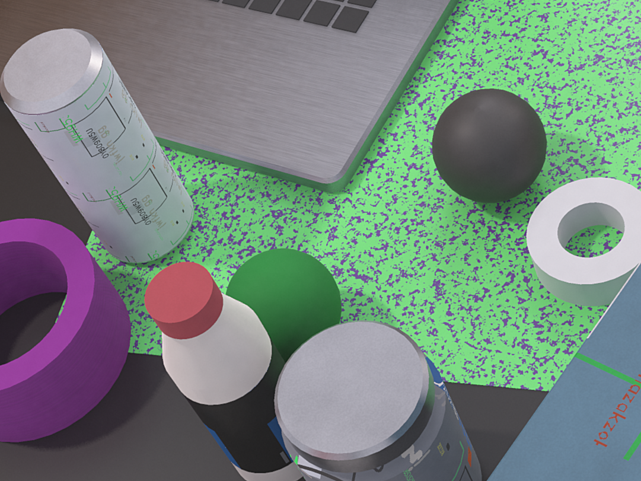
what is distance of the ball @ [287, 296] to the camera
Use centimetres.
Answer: About 74.9cm
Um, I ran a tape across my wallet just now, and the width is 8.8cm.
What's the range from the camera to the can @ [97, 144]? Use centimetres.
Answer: About 77.6cm
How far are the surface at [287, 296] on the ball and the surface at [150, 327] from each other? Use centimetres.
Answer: About 11cm
